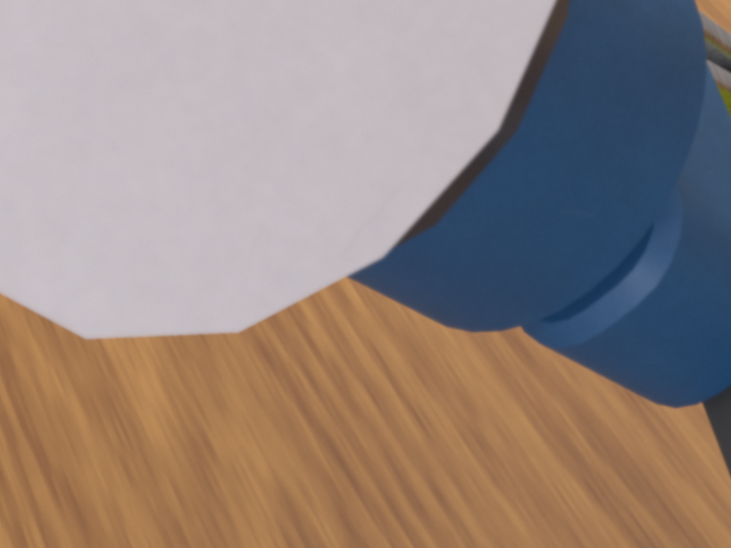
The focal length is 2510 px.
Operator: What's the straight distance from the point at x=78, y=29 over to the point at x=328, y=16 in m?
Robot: 0.036 m.
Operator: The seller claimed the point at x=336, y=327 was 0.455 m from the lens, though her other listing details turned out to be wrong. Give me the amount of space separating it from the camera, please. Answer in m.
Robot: 0.695 m.
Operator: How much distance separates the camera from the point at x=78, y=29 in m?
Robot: 0.29 m.
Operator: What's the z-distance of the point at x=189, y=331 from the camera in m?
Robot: 0.318 m.
